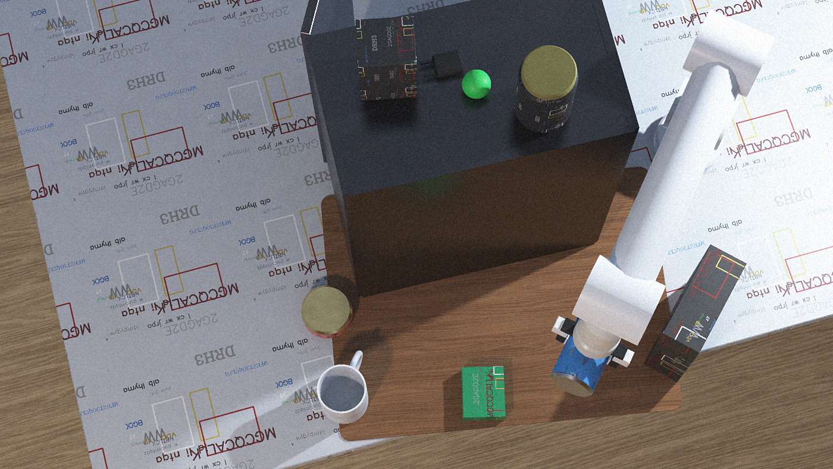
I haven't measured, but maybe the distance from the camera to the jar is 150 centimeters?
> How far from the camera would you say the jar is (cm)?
210 cm
